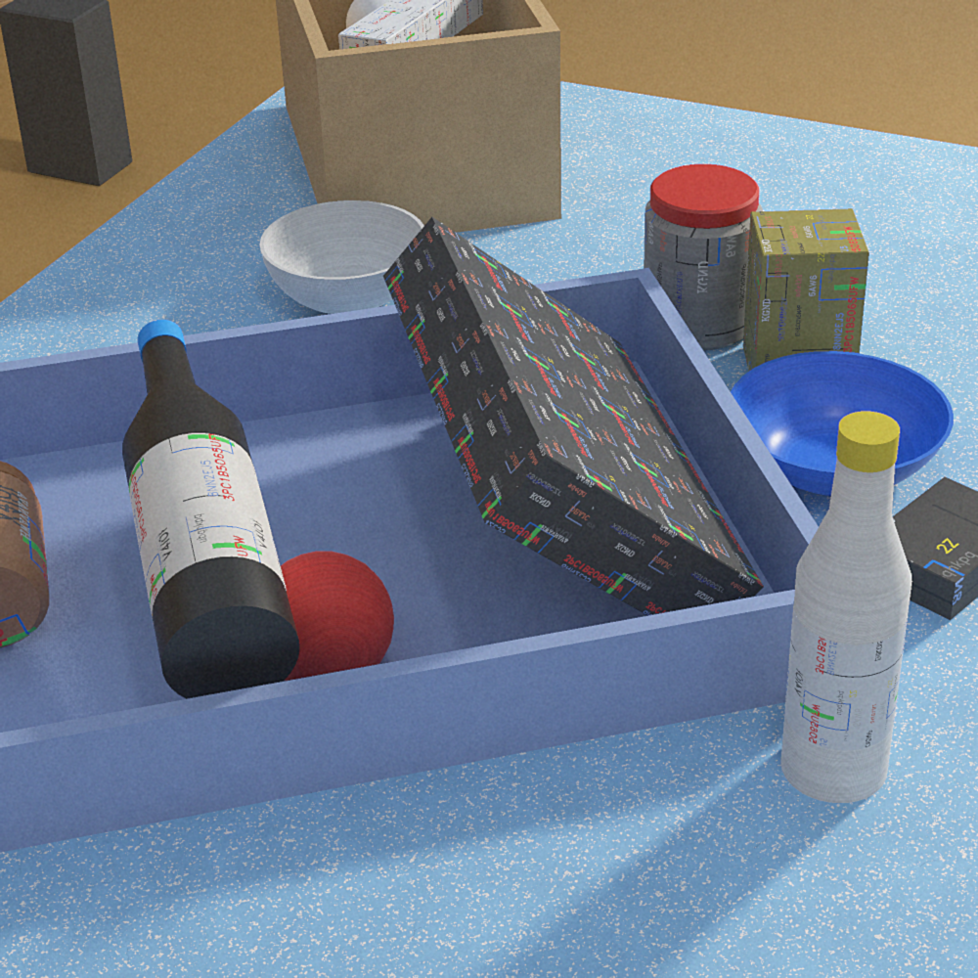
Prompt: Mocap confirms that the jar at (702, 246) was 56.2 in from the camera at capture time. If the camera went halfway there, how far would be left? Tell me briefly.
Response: That comes to 28.1 in.

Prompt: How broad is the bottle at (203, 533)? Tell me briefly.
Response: 3 in

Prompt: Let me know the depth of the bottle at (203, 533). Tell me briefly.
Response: Depth: 42.5 in.

